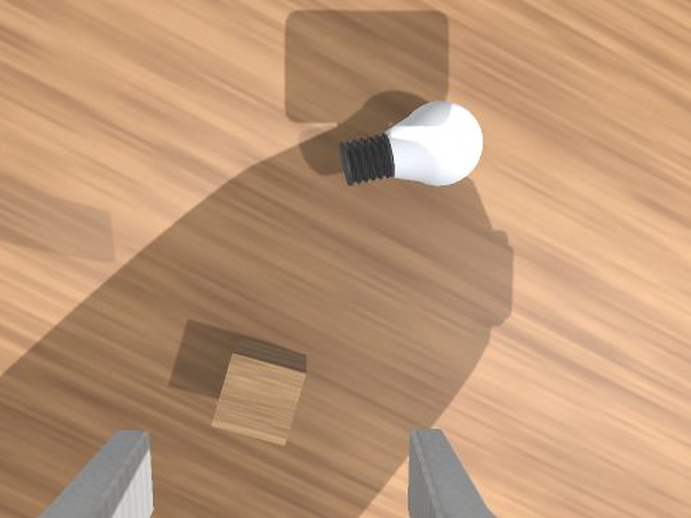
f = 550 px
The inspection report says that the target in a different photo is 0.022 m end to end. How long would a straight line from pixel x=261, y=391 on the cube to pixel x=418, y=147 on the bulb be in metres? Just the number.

0.101

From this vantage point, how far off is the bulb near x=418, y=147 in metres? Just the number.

0.191

